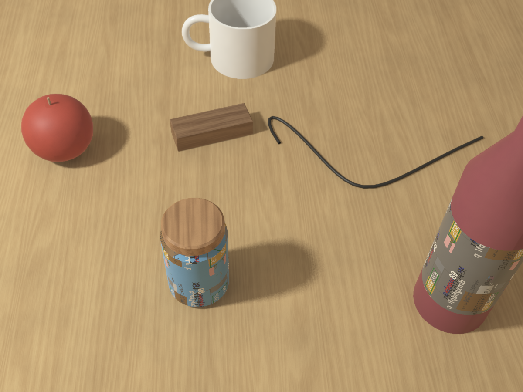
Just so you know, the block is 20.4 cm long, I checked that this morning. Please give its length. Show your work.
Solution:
True size: about 20.4 cm (given)
Answer: 20.4 cm
